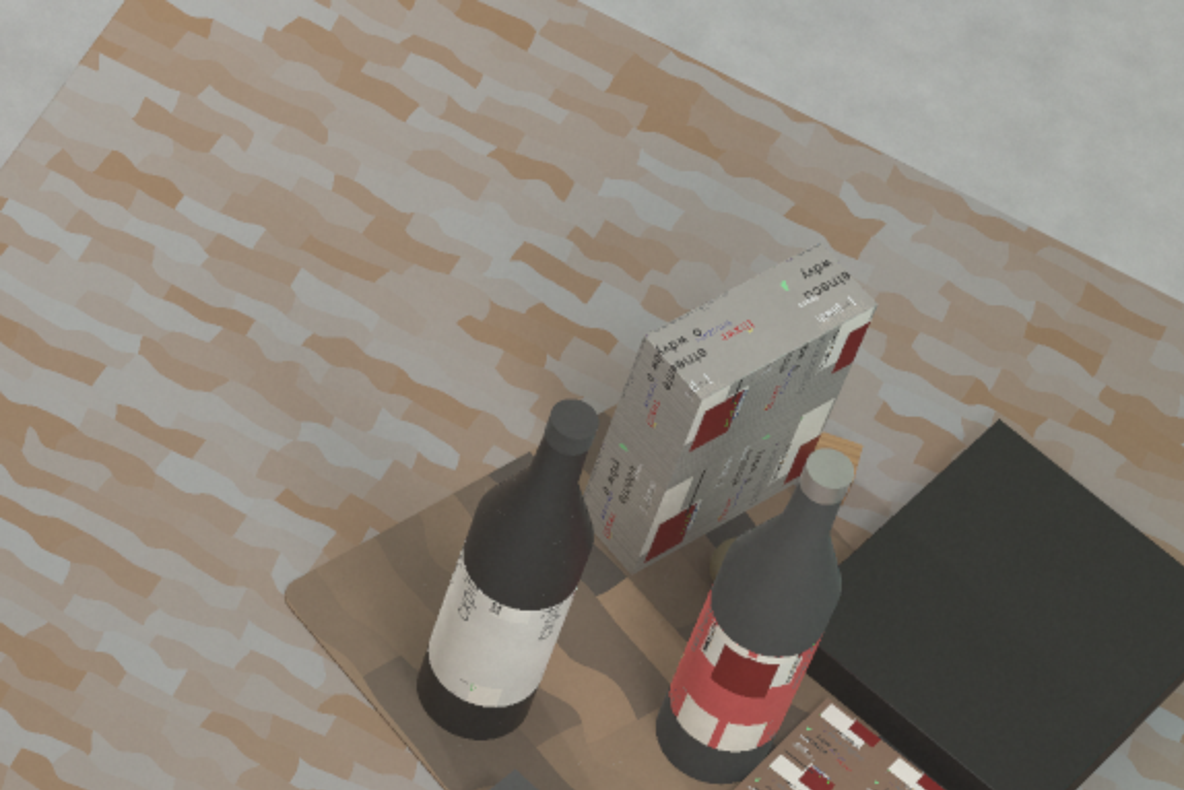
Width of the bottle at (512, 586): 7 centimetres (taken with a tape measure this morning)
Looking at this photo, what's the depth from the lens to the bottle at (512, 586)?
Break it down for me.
Physical span = 7.0 cm, as given
Edge pixels: (462, 547), (576, 589)
Span in the image = √((576 − 462)² + (589 − 547)²) = 121 px
Focal length ≈ 4980 px
Distance from the camera = focal length × physical span ÷ span in the image = 4980 × 7.0 ÷ 121 = 288.1 cm
